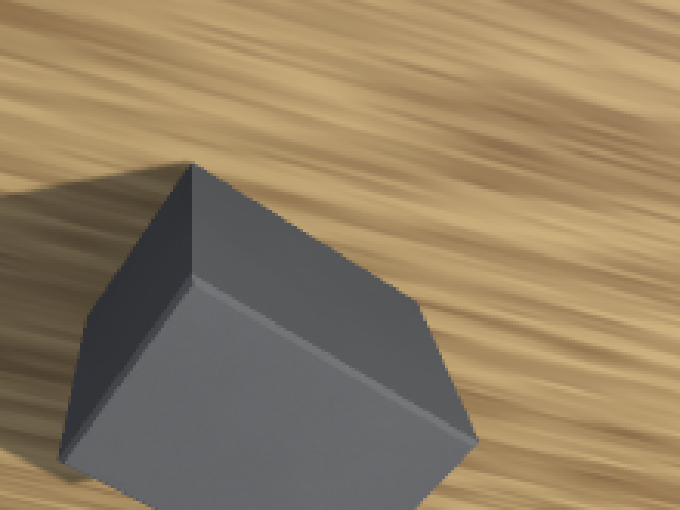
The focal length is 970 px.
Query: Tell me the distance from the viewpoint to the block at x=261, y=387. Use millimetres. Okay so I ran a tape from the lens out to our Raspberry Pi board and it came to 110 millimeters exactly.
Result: 129
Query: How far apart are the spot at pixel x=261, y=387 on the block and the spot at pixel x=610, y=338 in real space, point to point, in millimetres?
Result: 83
